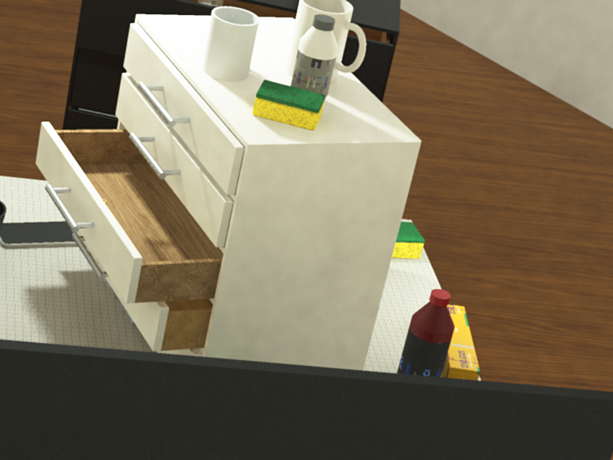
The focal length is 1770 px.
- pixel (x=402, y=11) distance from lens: 20.7 ft
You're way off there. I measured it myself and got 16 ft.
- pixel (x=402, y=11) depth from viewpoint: 16 ft
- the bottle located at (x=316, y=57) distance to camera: 6.3 ft
